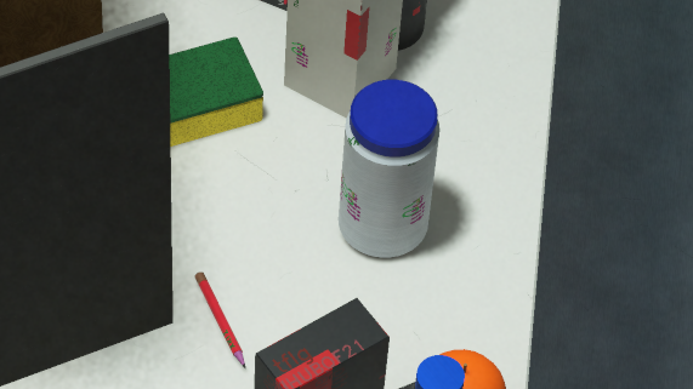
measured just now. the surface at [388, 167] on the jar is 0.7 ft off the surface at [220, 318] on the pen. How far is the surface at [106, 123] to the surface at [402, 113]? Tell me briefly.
1.4 ft
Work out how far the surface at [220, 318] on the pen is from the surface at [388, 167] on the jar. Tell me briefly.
0.7 ft, going by the figure you gave.
